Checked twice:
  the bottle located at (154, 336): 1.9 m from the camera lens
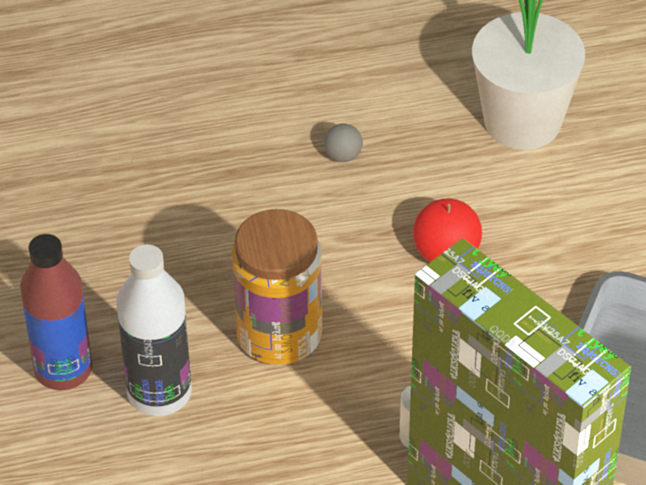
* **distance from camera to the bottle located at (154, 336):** 1.9 m
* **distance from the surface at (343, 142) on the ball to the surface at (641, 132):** 0.27 m
